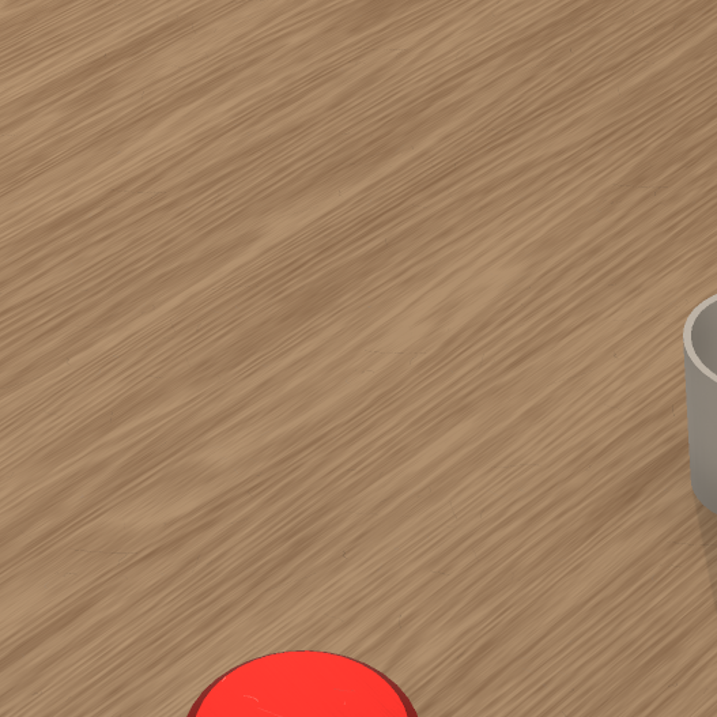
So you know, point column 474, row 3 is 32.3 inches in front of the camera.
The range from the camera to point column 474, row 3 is 32.3 inches.
